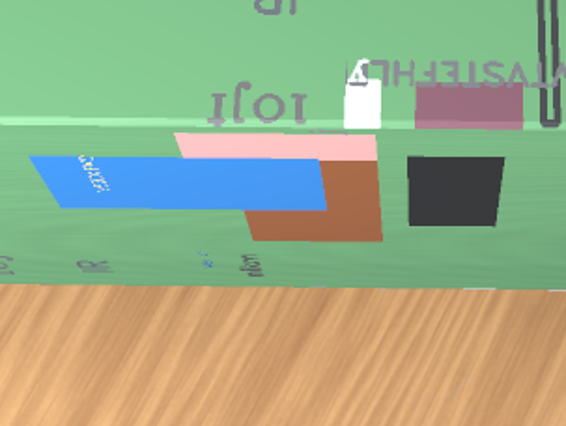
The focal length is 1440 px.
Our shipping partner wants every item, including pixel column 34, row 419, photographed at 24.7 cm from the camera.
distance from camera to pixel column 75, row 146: 19.7 cm
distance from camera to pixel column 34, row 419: 24.8 cm
